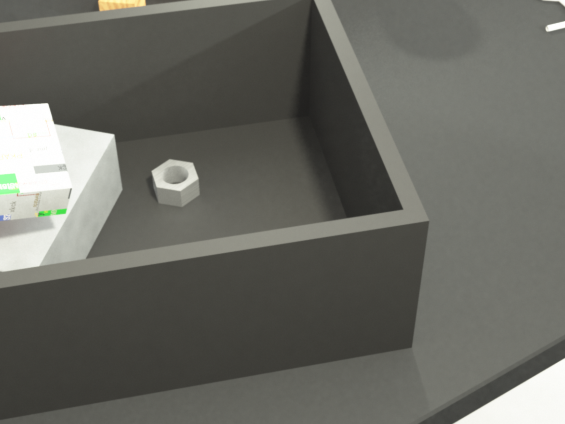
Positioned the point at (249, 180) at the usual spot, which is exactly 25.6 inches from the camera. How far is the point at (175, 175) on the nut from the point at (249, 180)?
1.8 inches

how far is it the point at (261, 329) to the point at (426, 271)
4.8 inches

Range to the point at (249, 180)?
25.6 inches

